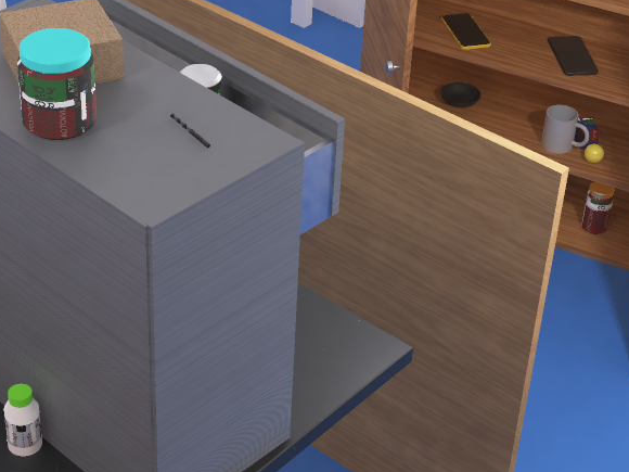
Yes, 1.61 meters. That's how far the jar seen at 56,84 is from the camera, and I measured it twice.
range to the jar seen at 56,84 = 1.61 meters.
